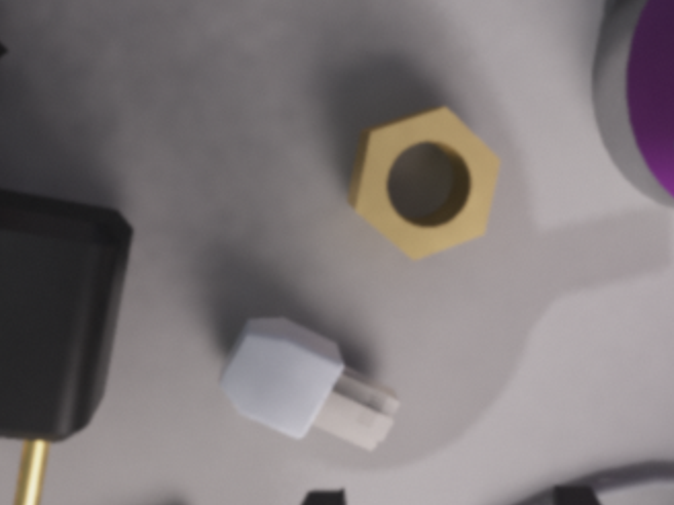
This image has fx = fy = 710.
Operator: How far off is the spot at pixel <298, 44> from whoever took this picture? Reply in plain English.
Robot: 13.8cm from the camera.
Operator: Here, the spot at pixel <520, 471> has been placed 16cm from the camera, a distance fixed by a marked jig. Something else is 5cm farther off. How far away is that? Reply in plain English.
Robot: That would be 21cm.
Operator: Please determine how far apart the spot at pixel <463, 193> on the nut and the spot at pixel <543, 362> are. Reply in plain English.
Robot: Straight line: 4.6cm.
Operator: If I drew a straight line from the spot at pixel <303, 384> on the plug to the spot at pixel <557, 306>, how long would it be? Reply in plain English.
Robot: I get 5.9cm.
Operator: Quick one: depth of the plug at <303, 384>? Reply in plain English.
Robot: It's 13.6cm away.
